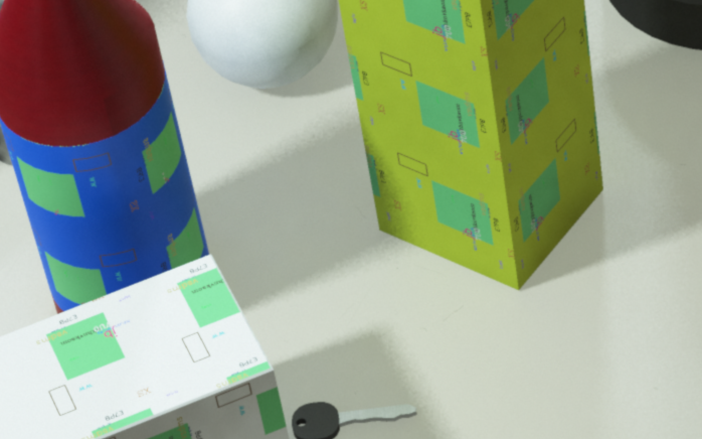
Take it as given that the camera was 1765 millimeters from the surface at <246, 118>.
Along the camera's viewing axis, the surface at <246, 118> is 1765 millimeters out.
